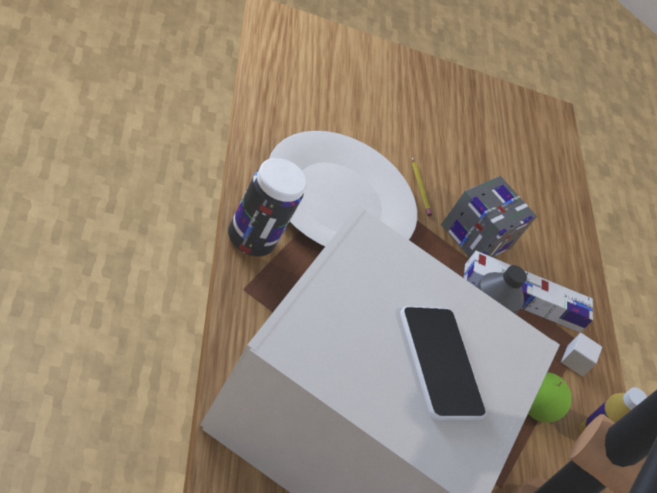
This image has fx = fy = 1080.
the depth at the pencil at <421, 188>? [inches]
67
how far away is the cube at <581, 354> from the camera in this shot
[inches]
61.5
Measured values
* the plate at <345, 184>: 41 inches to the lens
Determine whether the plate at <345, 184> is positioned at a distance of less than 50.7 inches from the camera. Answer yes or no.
yes
